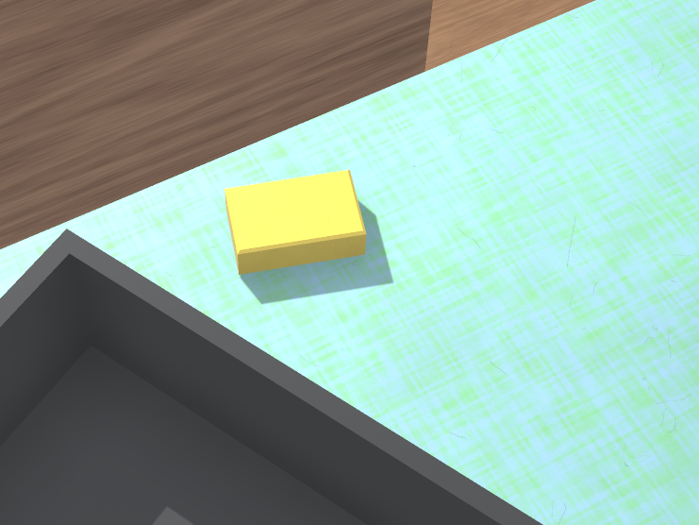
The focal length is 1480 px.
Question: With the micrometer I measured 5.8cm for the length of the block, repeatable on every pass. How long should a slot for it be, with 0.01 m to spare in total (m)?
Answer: 0.068 m

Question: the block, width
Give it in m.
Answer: 0.039 m

